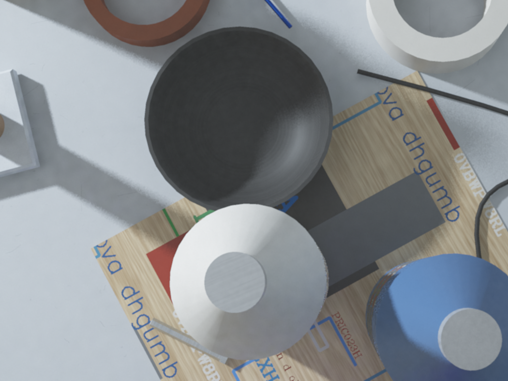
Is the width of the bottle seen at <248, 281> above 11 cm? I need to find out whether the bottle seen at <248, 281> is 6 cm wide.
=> No.
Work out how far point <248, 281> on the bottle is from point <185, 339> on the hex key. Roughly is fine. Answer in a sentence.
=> A string stretched from point <248, 281> on the bottle to point <185, 339> on the hex key would measure 32 cm.
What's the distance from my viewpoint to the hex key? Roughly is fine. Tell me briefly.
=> The scene depth at the hex key is 83 cm.
